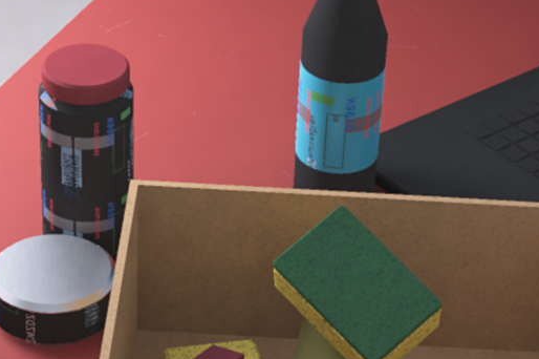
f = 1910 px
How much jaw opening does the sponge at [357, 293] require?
I'd estimate 6.3 cm.

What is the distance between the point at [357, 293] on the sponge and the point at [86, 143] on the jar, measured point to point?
approx 24.3 cm

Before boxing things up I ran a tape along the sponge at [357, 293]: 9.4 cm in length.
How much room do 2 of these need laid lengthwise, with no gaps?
That comes to 18.8 cm.

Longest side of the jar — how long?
It's 13.5 cm long.

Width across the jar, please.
6.3 cm wide.

